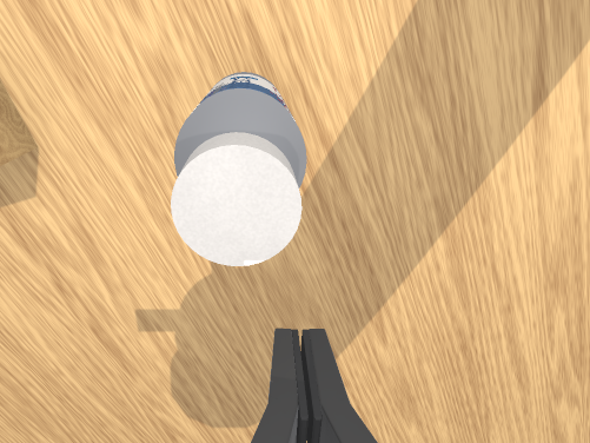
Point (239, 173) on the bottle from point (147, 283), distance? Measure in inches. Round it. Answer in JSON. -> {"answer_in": 7}
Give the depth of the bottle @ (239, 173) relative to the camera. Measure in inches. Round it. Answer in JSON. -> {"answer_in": 3}
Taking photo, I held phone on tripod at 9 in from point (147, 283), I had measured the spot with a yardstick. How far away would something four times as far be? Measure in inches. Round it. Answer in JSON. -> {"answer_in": 36}
